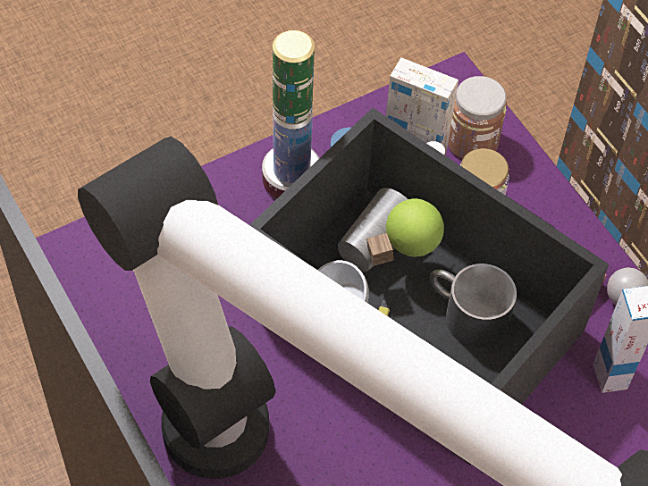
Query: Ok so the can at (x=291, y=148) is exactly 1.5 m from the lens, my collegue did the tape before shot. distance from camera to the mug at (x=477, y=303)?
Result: Around 1.51 m
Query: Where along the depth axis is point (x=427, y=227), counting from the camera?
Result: Around 1.45 m
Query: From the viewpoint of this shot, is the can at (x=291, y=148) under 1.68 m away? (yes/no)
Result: Yes
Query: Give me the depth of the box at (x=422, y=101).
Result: Around 1.51 m
